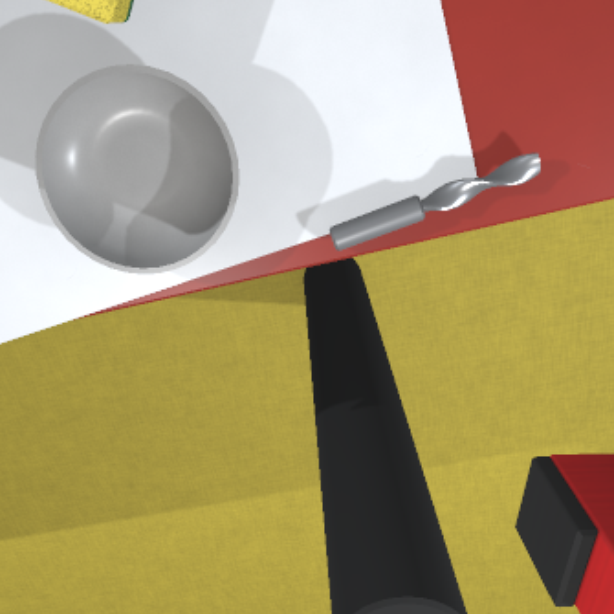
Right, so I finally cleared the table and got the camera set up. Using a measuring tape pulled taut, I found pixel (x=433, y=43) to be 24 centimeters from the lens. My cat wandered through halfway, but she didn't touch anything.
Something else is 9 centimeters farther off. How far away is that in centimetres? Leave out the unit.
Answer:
33
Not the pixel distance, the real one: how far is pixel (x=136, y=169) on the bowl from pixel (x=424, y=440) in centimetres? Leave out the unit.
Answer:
71
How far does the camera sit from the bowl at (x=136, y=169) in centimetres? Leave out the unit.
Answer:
25
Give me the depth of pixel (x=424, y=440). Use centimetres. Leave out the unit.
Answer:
89
